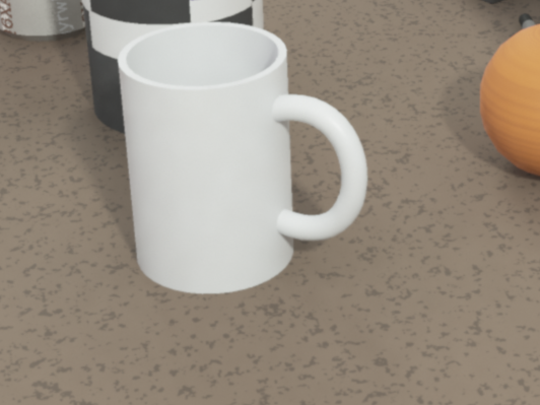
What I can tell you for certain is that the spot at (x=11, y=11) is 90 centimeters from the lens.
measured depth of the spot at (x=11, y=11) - 90 centimeters
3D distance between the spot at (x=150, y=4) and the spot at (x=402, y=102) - 16.2 centimeters
